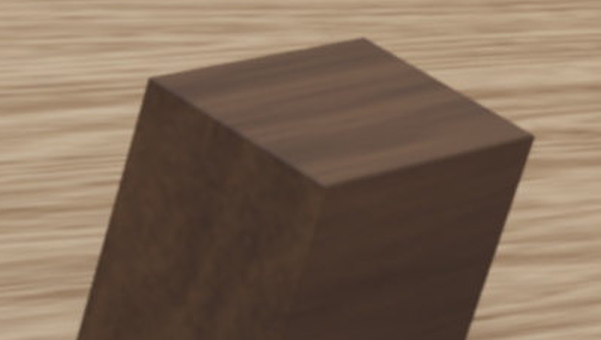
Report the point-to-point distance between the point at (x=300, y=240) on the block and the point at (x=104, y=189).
around 0.138m
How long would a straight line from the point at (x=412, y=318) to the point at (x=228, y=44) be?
around 0.213m
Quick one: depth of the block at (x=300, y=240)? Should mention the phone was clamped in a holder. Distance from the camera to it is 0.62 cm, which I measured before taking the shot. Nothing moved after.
About 0.622m, going by the photo. Is 0.62 cm a typo?
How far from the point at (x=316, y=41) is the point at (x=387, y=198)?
around 0.256m
